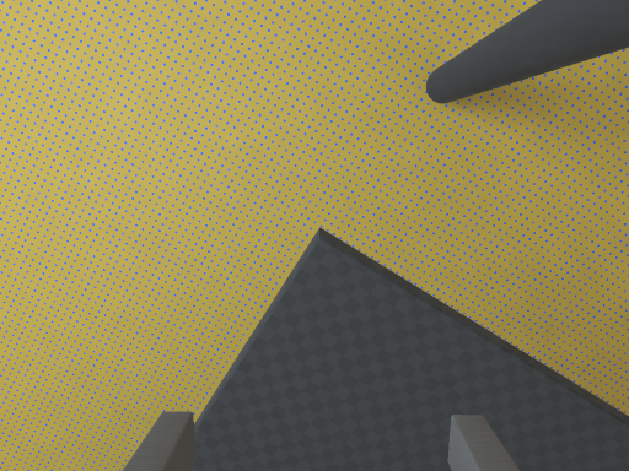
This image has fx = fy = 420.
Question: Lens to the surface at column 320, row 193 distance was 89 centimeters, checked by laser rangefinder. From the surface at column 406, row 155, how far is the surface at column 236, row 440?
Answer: 71.1 centimeters

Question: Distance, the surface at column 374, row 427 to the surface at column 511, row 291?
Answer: 77.4 centimeters

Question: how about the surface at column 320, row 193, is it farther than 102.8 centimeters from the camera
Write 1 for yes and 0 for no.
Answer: 0

